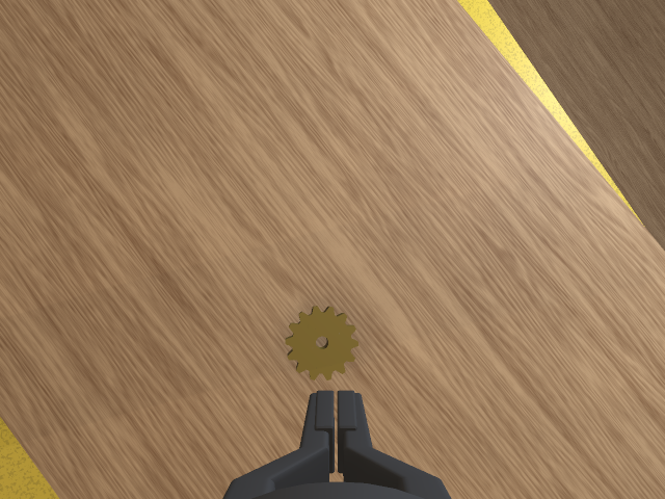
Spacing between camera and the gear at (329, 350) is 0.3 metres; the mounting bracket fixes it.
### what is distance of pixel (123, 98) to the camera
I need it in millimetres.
325 millimetres.

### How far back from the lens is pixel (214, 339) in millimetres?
308 millimetres.

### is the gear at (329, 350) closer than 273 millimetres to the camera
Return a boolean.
False

